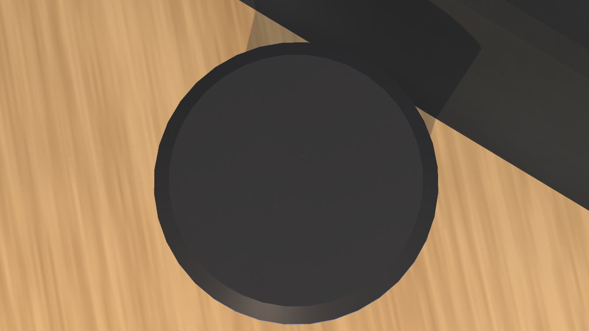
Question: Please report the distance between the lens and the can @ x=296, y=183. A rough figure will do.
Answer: 23 cm.

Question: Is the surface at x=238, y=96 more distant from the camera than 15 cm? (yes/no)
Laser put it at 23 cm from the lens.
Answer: Yes.

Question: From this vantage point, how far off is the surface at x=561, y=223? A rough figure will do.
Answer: 34 cm.

